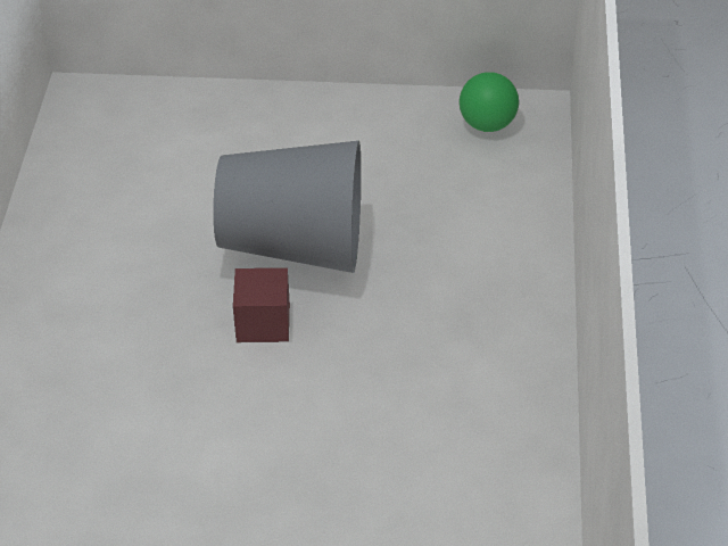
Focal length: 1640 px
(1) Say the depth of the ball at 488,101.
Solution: 1.155 metres
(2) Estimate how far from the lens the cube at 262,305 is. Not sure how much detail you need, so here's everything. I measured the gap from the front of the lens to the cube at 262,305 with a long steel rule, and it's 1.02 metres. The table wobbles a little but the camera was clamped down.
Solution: 1.02 metres
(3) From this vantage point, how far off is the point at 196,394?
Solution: 1.013 metres
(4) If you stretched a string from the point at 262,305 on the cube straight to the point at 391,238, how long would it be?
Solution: 0.129 metres
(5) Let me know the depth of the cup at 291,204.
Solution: 1.033 metres
